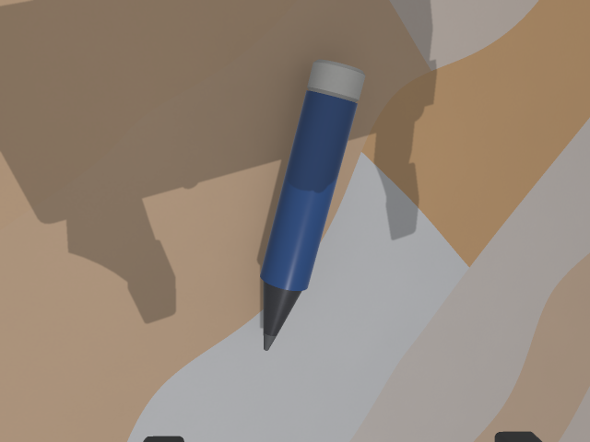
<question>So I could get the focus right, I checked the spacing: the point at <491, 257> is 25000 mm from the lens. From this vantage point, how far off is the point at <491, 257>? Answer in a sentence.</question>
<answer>I think there's been a mix-up: it looks like 199 mm, not 25000 mm.</answer>
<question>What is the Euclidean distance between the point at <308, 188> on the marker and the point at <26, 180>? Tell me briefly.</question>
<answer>Around 74 mm, point to point.</answer>
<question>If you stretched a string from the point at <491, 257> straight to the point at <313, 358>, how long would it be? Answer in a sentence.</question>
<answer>I get 79 mm.</answer>
